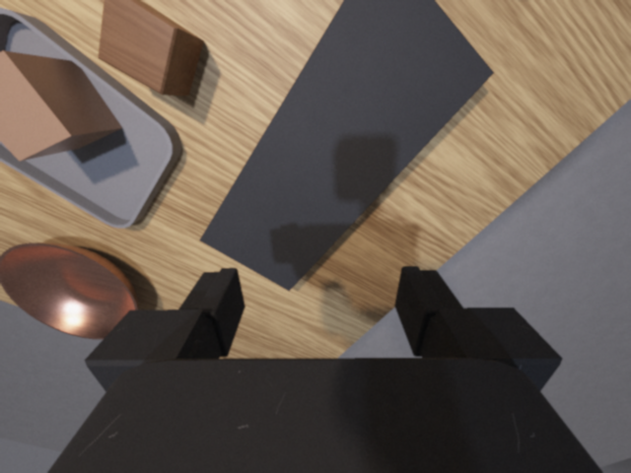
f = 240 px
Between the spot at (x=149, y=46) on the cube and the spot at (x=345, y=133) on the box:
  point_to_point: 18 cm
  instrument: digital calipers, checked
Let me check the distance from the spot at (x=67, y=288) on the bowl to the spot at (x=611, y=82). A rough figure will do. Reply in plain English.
Straight line: 75 cm.
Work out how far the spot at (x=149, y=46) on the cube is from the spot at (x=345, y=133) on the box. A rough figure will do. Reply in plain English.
It comes to 18 cm.
